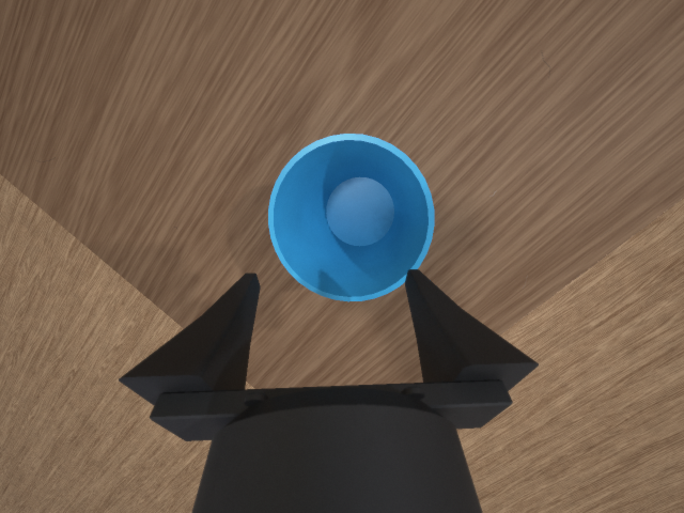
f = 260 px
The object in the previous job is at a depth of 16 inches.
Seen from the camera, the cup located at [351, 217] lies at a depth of 9 inches.
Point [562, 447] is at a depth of 49 inches.
